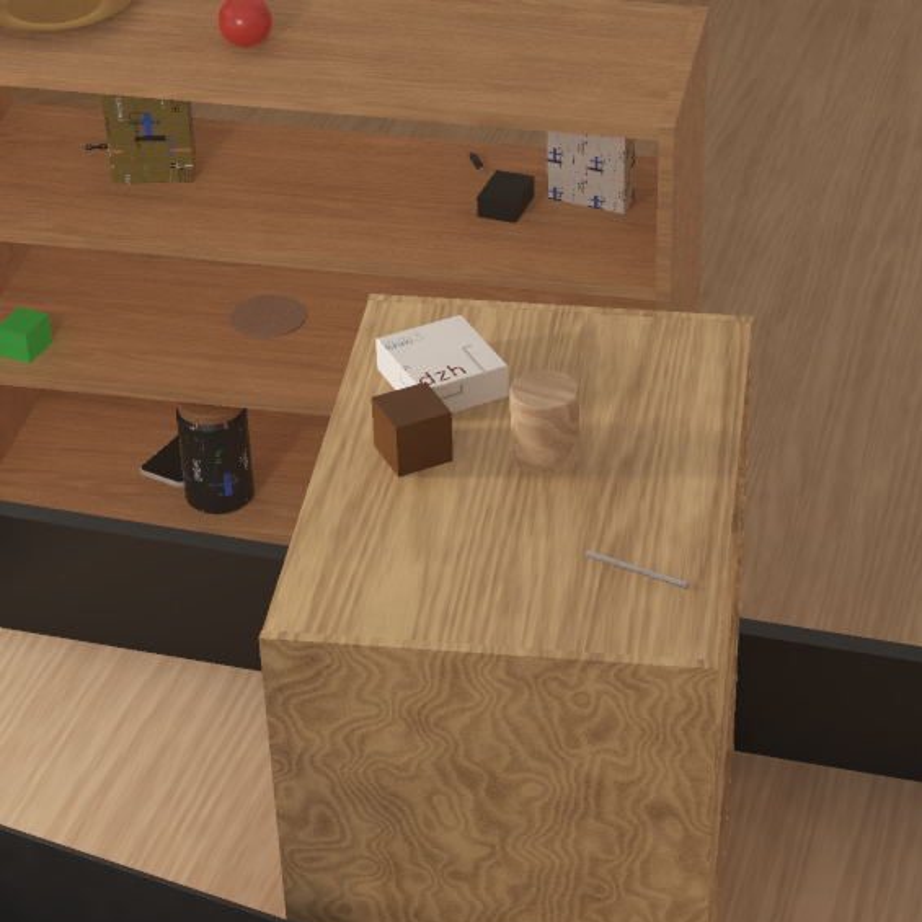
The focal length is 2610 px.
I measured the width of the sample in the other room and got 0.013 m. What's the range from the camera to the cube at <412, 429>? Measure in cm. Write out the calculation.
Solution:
Real size: about 5.9 cm
Edges: (374, 440), (451, 418)
Size in pixels = sqrt((451 - 374)^2 + (440 - 418)^2) = 80 px
Depth = focal length * real size / size in pixels = 2610 * 5.9 / 80 = 192.5 cm
